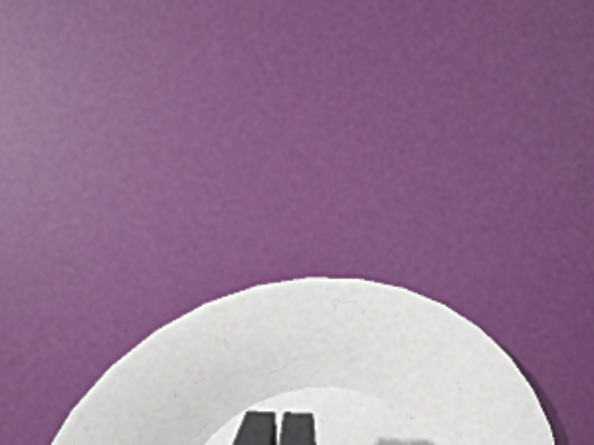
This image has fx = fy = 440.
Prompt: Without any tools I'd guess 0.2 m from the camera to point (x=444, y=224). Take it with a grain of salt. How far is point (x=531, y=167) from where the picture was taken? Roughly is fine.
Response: 0.19 m.

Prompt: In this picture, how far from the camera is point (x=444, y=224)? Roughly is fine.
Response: 0.18 m.

